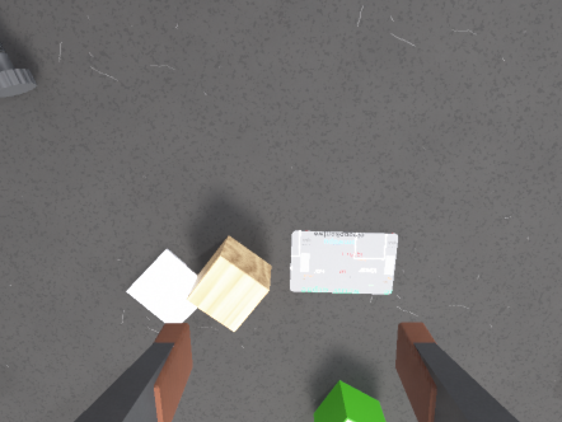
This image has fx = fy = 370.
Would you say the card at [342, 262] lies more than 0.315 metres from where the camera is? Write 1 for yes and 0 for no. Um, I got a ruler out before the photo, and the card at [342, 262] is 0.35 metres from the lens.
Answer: 1
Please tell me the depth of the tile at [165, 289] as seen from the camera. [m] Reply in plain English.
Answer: 0.356 metres.
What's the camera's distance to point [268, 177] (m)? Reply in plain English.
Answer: 0.329 metres.
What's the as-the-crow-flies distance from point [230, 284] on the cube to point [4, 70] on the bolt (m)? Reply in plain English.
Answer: 0.245 metres
